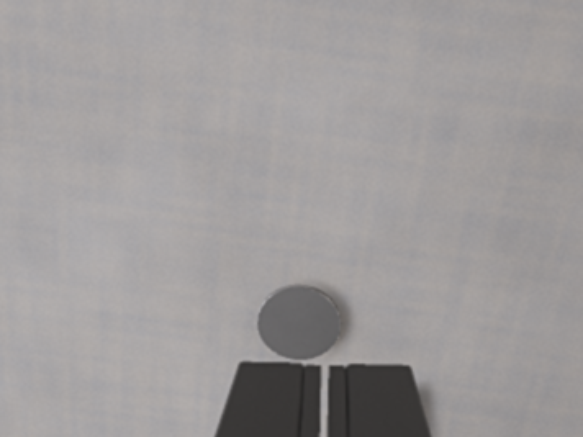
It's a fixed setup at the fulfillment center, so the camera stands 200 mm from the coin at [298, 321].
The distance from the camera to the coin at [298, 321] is 200 mm.
